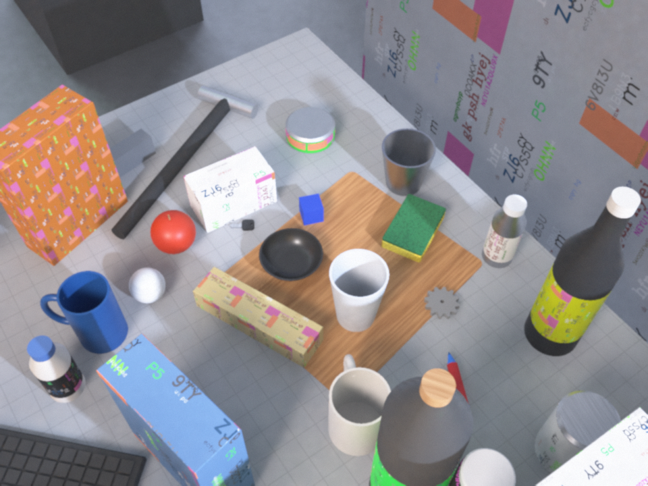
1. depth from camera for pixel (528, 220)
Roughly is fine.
135 cm
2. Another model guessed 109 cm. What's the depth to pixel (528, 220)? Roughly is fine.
135 cm
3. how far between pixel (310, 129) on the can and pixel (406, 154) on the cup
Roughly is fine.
17 cm
